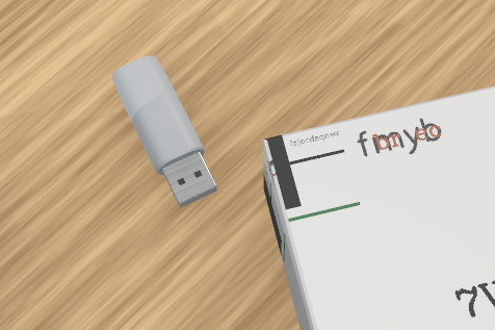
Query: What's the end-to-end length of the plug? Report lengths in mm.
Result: 47 mm
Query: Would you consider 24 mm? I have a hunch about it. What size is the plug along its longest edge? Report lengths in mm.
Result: 47 mm
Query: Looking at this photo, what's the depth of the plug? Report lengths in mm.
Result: 347 mm
